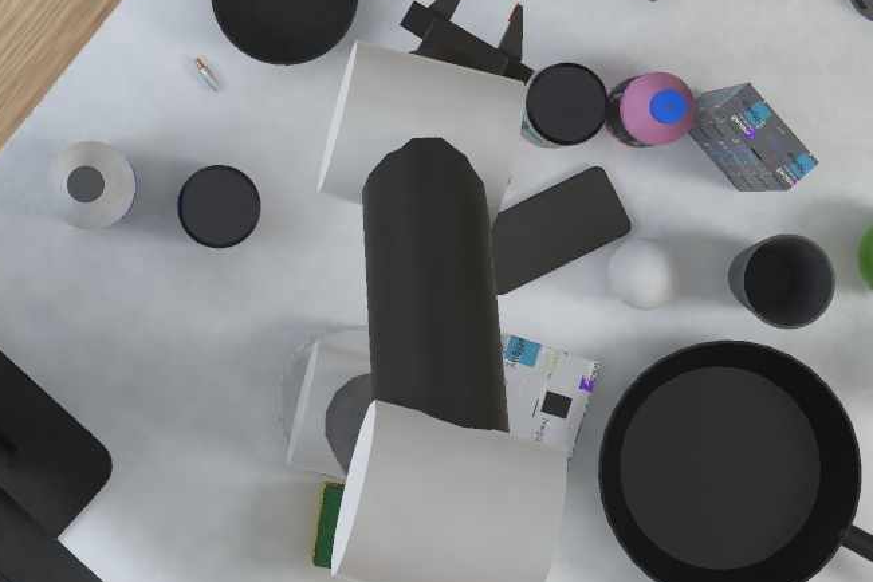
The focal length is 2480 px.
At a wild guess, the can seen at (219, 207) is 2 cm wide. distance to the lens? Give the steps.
Actual span ≈ 7.4 cm
Edges: (177, 206), (260, 206)
Span in pixels = 260 - 177 = 83 px
Distance from the camera = focal length × actual span / span in pixels = 2480 × 7.4 / 83 = 221.1 cm
